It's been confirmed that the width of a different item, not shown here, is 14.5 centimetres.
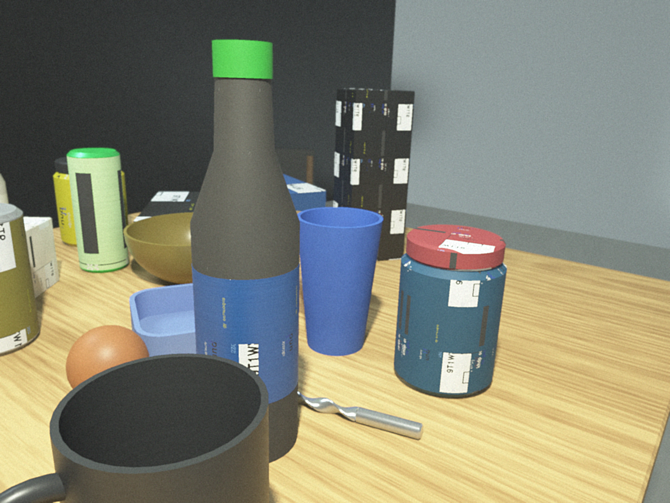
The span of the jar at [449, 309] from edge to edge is 7.1 centimetres.
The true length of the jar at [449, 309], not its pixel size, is 12.4 centimetres.
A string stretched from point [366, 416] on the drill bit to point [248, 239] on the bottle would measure 15.1 centimetres.
